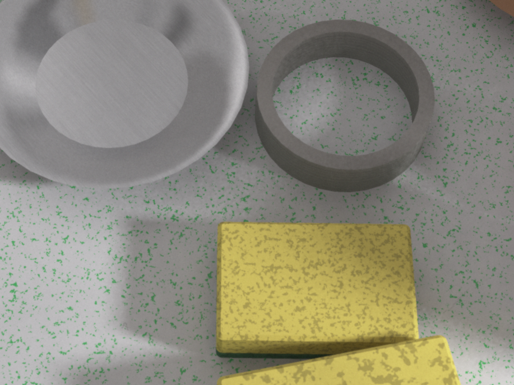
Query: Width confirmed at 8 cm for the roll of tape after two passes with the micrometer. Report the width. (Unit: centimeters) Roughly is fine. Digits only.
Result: 8
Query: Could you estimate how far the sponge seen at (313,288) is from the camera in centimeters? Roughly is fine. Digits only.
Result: 48
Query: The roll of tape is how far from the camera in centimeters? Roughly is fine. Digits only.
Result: 56
